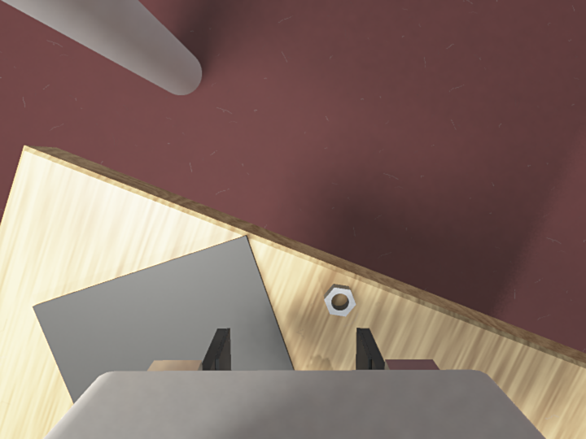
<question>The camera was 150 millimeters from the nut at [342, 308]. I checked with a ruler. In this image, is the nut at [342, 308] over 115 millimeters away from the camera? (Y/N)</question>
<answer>Y</answer>
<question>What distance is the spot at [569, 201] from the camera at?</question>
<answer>About 675 millimeters</answer>
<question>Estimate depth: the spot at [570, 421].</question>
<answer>About 157 millimeters</answer>
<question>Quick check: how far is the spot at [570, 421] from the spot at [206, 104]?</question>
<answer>About 624 millimeters</answer>
